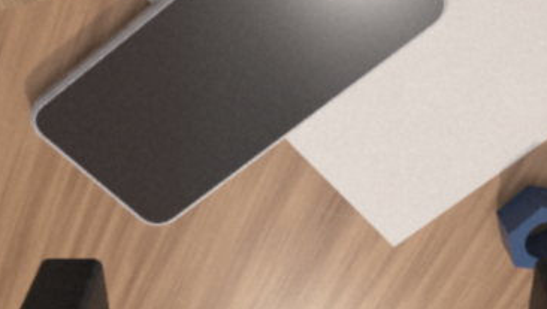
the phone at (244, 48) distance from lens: 298 millimeters.
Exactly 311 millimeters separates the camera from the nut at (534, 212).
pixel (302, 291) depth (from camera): 340 millimeters.
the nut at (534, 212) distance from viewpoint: 311 millimeters.
